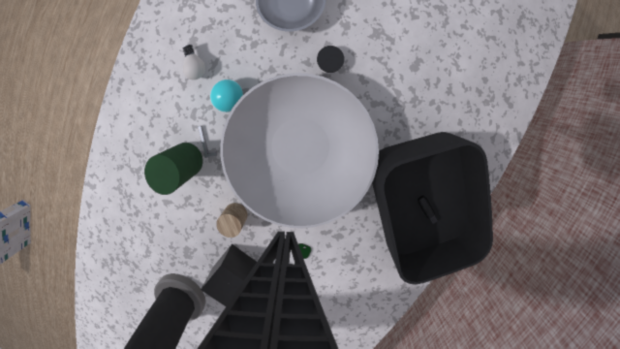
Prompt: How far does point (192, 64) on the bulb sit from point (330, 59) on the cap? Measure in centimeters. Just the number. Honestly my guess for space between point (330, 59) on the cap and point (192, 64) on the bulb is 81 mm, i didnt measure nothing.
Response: 16.6

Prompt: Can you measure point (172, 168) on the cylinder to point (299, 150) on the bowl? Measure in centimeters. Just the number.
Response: 15.6

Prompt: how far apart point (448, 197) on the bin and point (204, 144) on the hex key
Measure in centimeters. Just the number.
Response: 33.8

